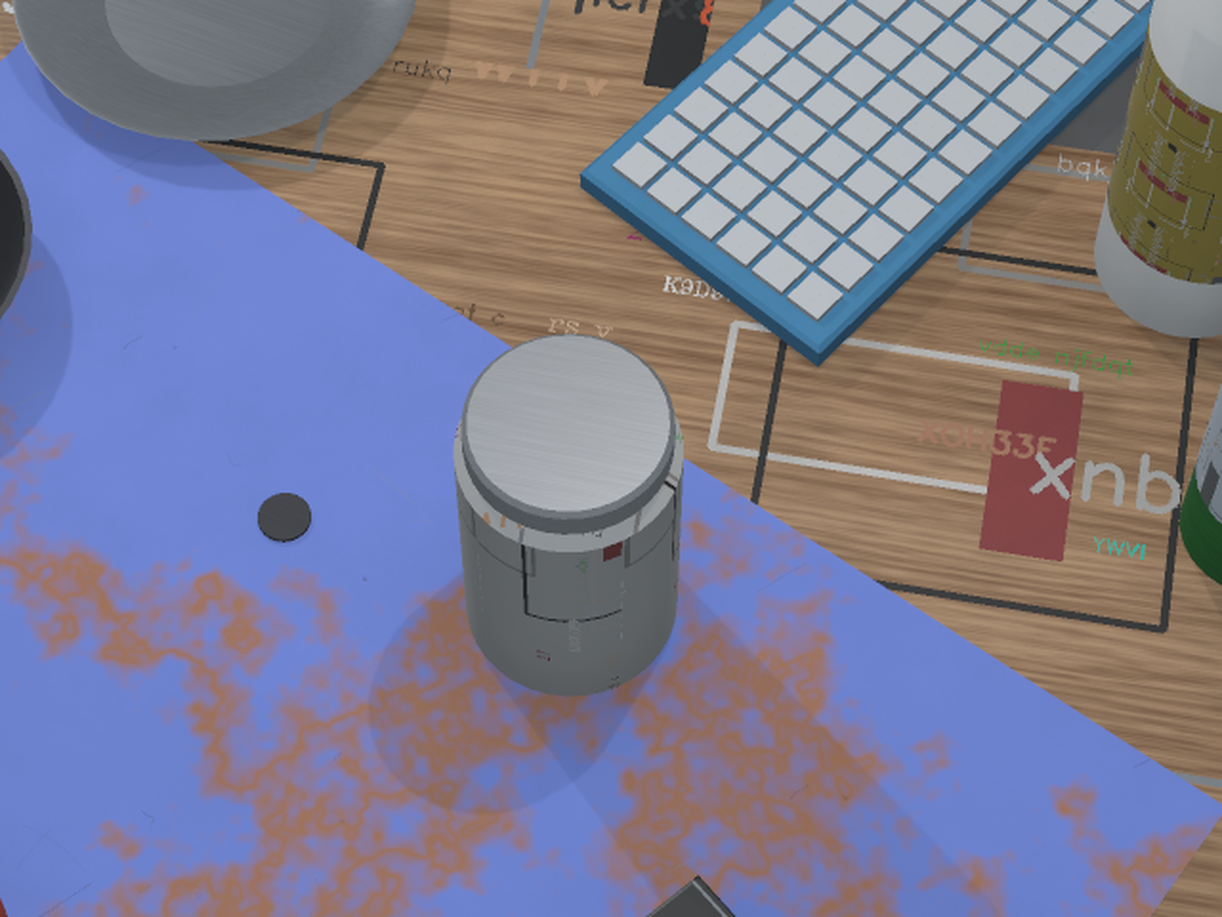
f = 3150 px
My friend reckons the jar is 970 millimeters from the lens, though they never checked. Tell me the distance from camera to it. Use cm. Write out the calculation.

Physical size ~ 7.8 cm
Endpoints: (459, 514), (680, 514)
Size in pixels = 680 - 459 = 221 px
Depth = focal length * physical size / size in pixels = 3150 * 7.8 / 221 = 111.2 cm
